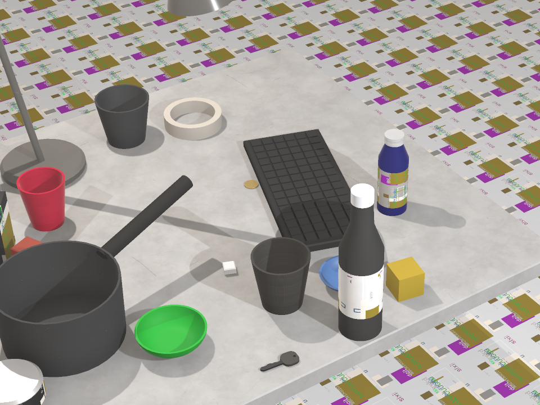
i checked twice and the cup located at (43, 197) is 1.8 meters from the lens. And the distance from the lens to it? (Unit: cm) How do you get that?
Depth = 180.0 cm (your figure)
Answer: 180.0 cm
